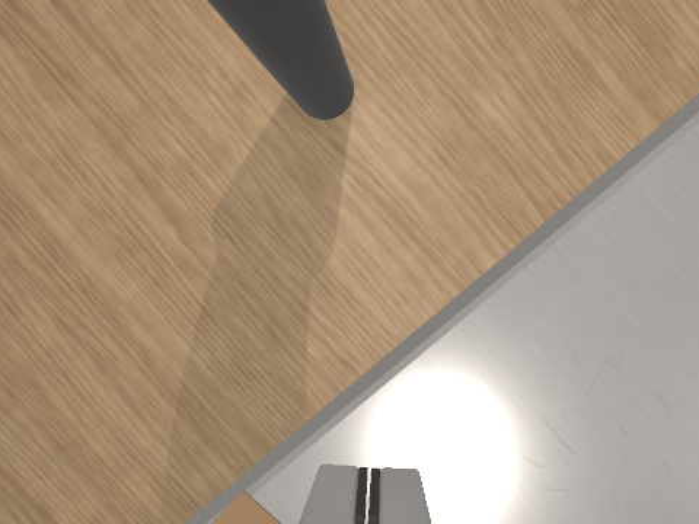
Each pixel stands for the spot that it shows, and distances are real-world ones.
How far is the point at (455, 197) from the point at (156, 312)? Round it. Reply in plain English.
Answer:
Roughly 19 inches in a straight line.
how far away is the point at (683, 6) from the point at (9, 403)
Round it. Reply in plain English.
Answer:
They're about 47 inches apart.
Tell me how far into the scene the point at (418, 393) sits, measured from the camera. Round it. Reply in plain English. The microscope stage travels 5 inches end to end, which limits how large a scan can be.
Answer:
6 inches, roughly.
